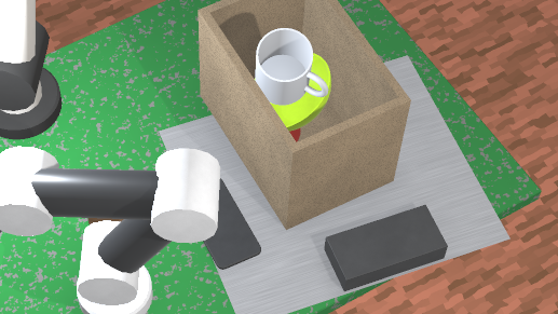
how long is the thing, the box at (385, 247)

Around 18 centimetres.

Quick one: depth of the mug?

Around 196 centimetres.

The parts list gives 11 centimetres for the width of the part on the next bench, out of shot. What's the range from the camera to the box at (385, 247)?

Around 193 centimetres.

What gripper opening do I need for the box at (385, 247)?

Around 9 centimetres.

